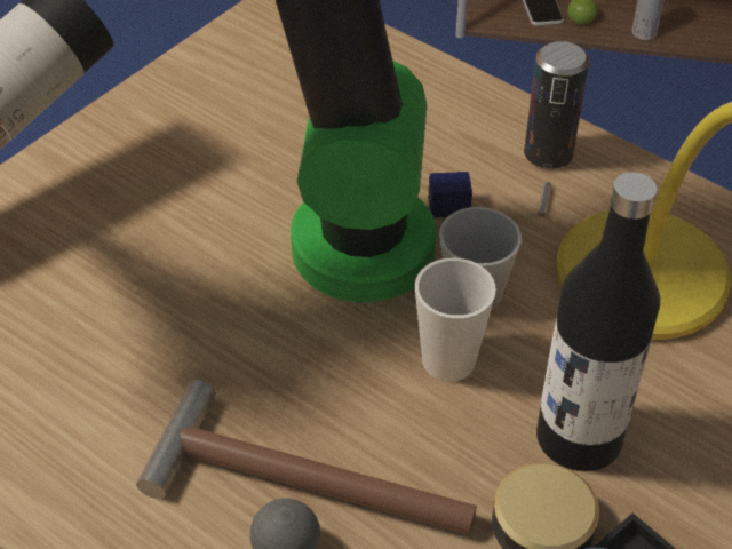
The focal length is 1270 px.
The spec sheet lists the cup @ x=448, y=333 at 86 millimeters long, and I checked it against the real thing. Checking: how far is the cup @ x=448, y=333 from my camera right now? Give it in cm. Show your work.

Actual size = 8.6 cm (given)
Opposite edges: (455, 259), (455, 380)
Apparent size = 380 - 259 = 121 px
Distance = focal length * actual size / apparent size = 1270 * 8.6 / 121 = 90.3 cm
